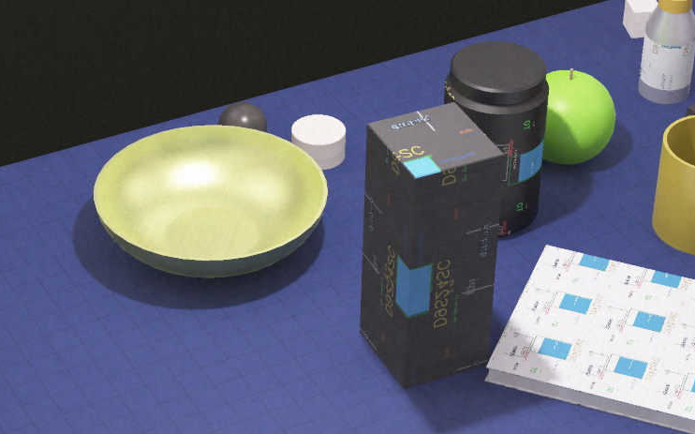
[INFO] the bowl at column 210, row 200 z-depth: 1.74 m
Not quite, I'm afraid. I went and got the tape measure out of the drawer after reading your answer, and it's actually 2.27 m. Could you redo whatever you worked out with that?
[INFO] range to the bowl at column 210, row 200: 2.27 m
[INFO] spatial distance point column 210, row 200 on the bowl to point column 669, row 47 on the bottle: 0.58 m
